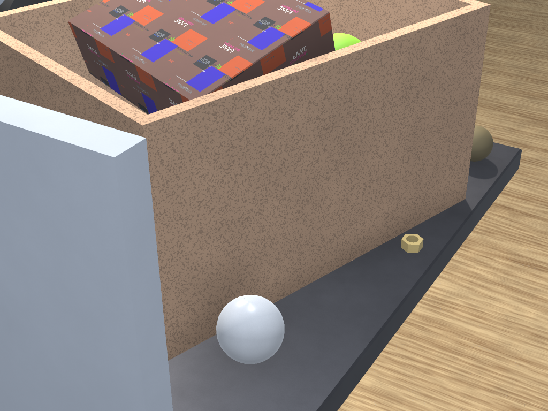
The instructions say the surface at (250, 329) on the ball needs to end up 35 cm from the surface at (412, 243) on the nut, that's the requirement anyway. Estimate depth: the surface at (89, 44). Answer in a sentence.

The depth of the surface at (89, 44) is 76.5 cm.

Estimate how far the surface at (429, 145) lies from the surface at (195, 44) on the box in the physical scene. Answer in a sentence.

The surface at (195, 44) on the box and the surface at (429, 145) are 26.6 cm apart.

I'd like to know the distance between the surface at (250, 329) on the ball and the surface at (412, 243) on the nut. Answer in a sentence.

A string stretched from the surface at (250, 329) on the ball to the surface at (412, 243) on the nut would measure 23.7 cm.

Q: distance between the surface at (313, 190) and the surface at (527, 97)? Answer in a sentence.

The vector from the surface at (313, 190) to the surface at (527, 97) has a length of 218 cm.

